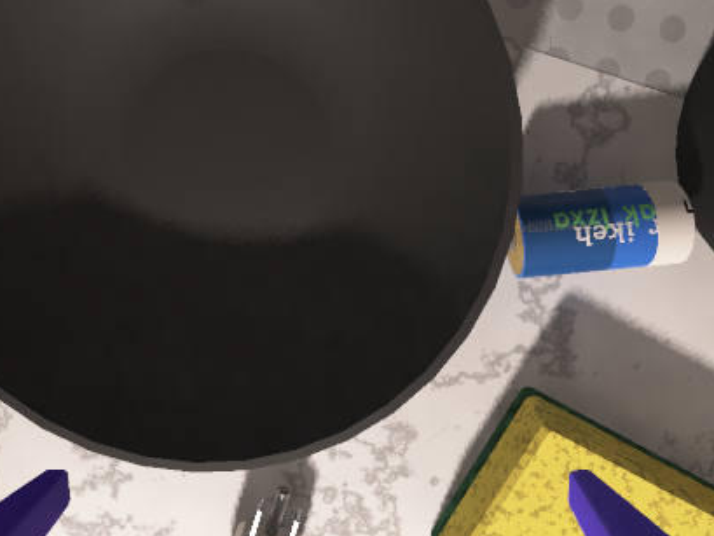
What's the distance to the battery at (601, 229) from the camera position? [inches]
roughly 6.8 inches
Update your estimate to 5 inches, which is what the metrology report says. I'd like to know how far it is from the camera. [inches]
5 inches
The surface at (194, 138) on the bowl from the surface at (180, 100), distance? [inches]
roughly 0.4 inches
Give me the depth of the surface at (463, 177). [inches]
roughly 4.8 inches
